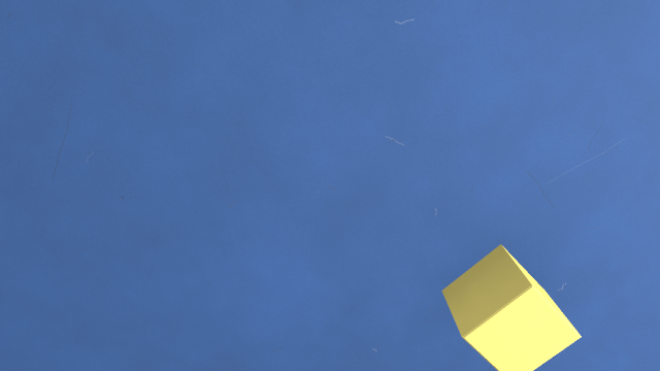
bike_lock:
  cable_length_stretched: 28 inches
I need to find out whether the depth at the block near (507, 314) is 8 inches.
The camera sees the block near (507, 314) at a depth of 7 inches.
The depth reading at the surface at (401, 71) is 7 inches.
